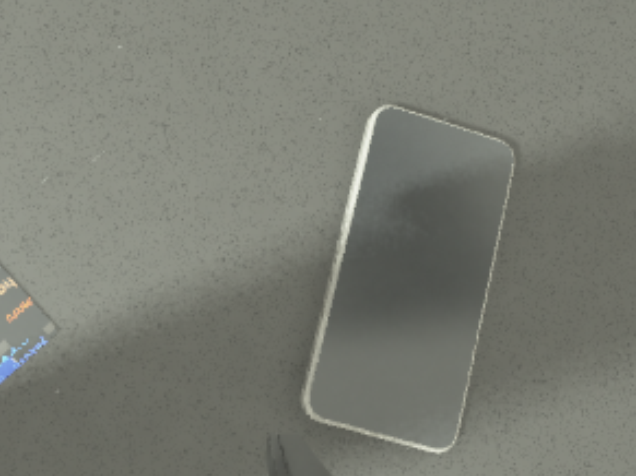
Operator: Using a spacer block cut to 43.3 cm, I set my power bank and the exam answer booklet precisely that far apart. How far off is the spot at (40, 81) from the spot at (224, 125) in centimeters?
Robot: Approx. 9 cm.
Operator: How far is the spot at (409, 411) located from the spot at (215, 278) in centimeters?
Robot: Approx. 11.1 cm.
